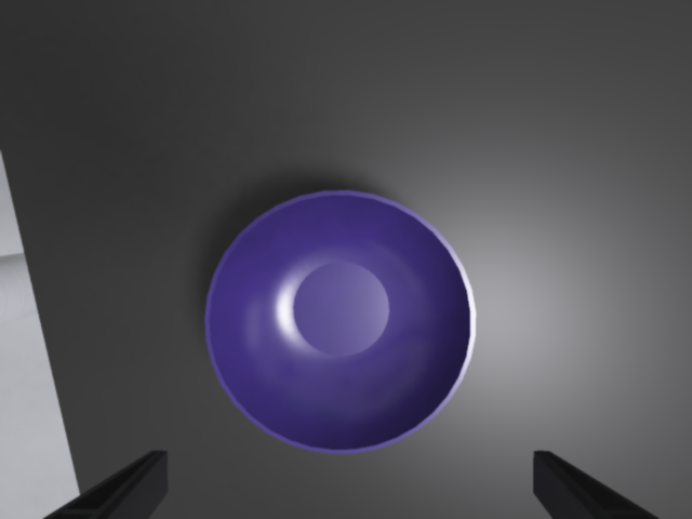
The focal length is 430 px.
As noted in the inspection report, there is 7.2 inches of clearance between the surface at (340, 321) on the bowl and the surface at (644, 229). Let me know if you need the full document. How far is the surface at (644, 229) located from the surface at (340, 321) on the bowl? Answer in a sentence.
The answer is 7.2 inches.
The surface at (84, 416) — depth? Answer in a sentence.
That's 10.3 inches.
